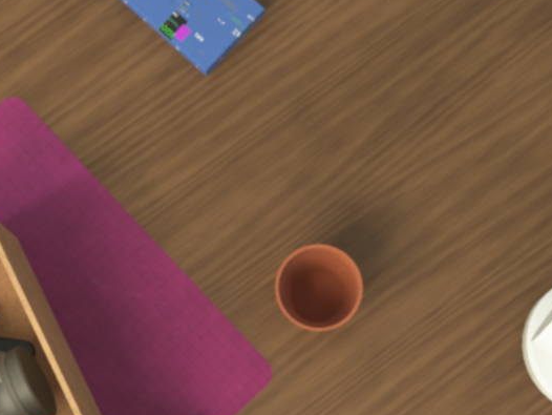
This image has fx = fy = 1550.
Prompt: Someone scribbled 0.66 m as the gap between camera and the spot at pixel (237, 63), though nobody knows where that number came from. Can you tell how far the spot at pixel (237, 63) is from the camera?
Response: about 1.52 m

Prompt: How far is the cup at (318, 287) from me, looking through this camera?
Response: about 1.48 m

